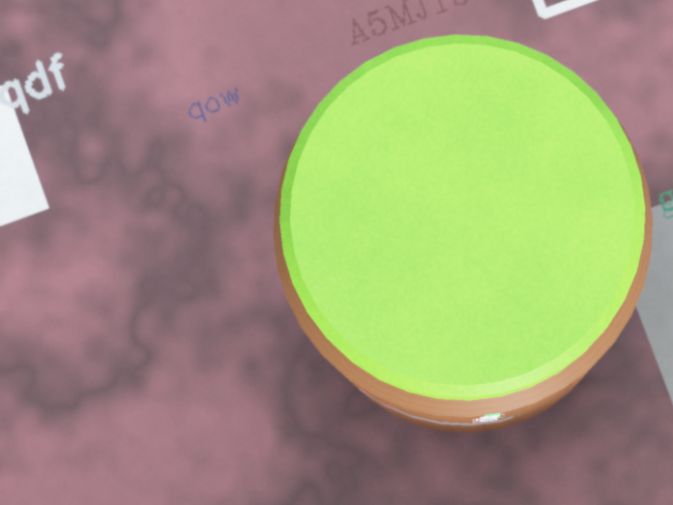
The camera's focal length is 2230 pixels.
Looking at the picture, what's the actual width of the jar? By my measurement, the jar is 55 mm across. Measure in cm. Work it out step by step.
Actual size ≈ 5.5 cm (from the question)
So the width is 5.5 cm.
